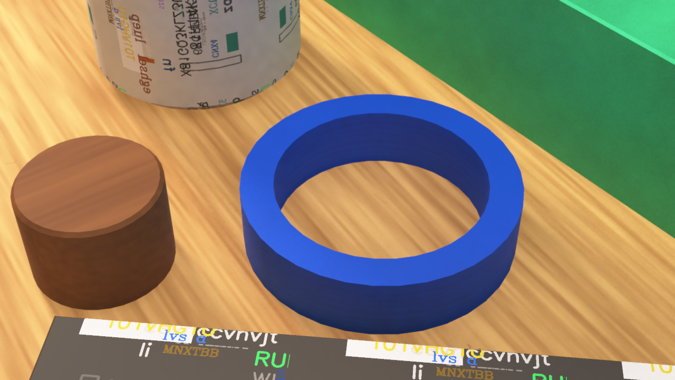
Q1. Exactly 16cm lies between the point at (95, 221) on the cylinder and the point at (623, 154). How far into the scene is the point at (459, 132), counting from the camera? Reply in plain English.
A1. It's 31.8cm away.

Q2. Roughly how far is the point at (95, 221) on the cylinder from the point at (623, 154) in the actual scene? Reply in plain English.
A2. Using the given value, 16cm.

